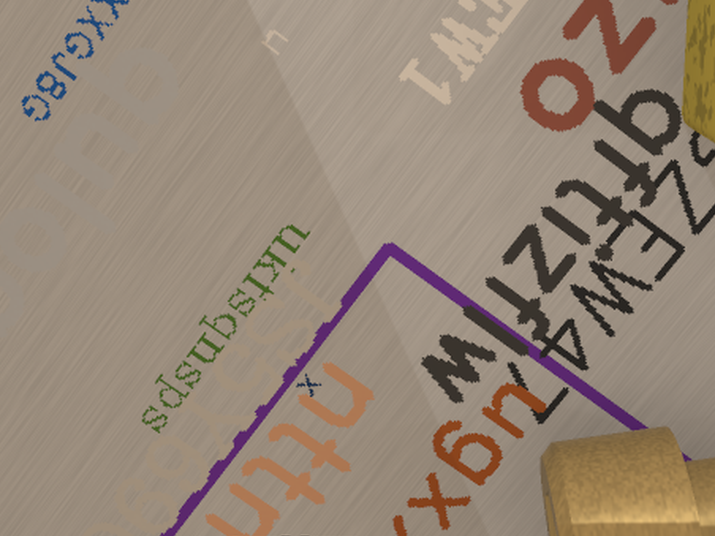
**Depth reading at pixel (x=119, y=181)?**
roughly 20 cm

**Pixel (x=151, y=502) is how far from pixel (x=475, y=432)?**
roughly 5.5 cm

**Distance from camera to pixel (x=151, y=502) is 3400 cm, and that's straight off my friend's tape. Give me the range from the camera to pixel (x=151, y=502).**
About 21.4 cm, going by the photo. Is 3400 cm a typo?

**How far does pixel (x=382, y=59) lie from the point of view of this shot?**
roughly 19.4 cm

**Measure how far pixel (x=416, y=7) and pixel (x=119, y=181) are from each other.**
roughly 5.4 cm

